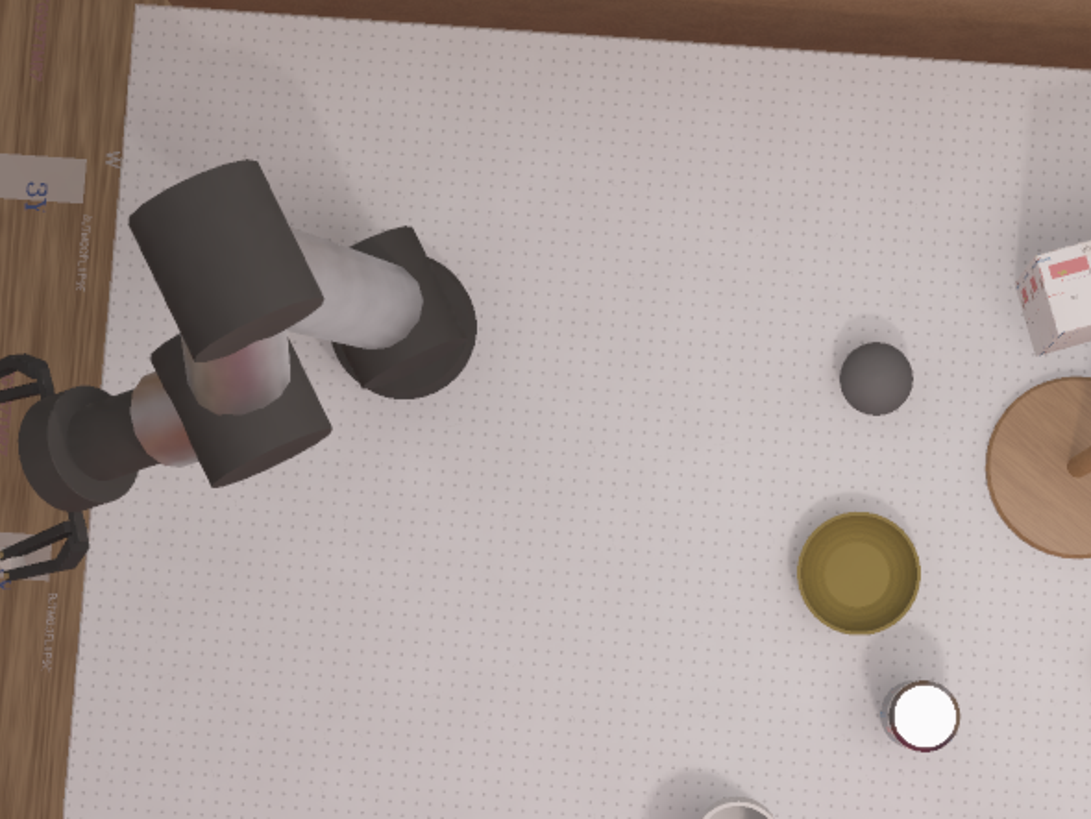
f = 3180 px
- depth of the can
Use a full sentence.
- The camera depth at the can is 2.35 m.
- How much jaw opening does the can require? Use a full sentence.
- The span of the can from edge to edge is 0.06 m.
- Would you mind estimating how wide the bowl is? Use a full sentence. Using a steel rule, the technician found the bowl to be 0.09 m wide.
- The bowl has a width of 0.09 m.
